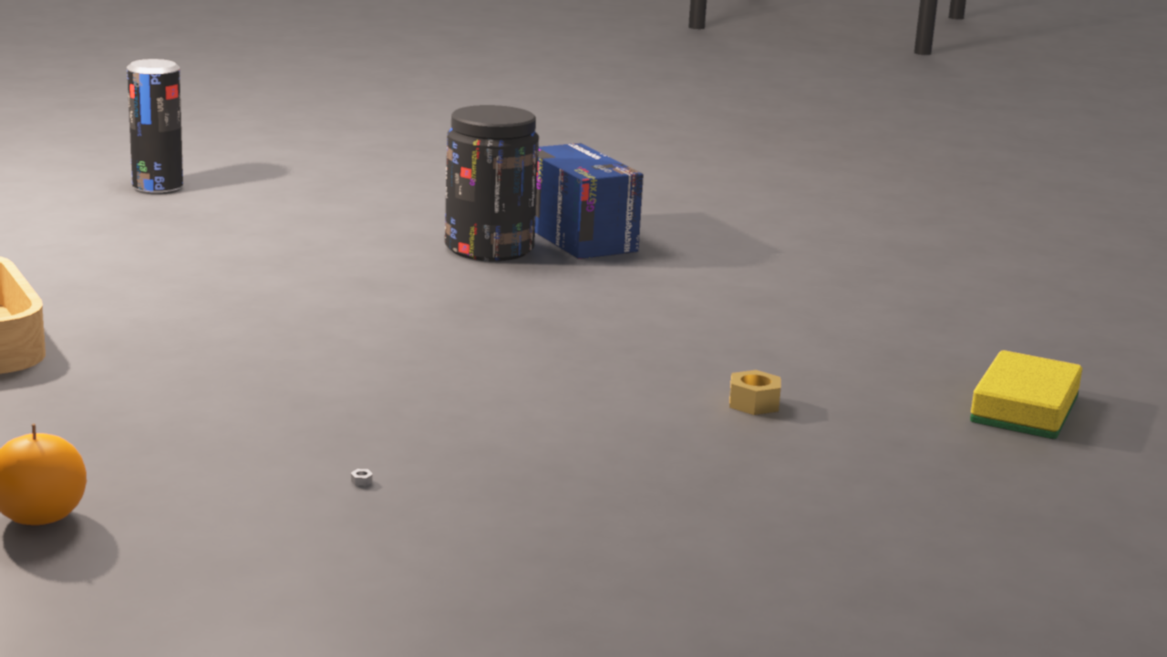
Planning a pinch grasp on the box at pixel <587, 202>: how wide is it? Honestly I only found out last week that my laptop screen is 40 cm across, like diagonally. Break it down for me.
Depth ≈ 168.8 cm
Edge pixels: (536, 199), (641, 203)
Size in pixels = √((641 − 536)² + (203 − 199)²) = 105 px
Focal length ≈ 1710 px
Actual size = depth × size in pixels / focal length = 168.8 × 105 / 1710 = 10.4 cm
